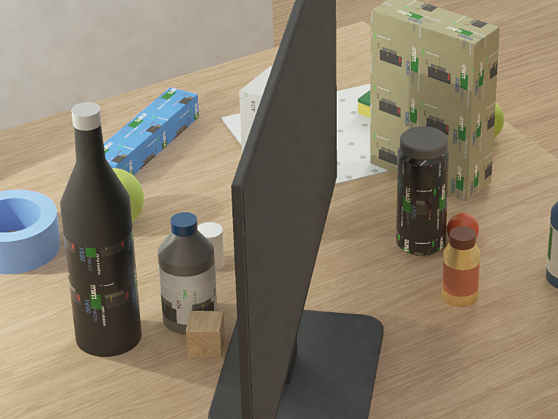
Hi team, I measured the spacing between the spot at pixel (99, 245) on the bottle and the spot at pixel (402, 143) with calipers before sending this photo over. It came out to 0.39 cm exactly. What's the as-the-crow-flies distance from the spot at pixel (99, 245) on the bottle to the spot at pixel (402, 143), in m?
I think there's been a mix-up: it looks like 0.39 m, not 0.39 cm.
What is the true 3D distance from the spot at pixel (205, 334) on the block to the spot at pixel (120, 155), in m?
0.4 m
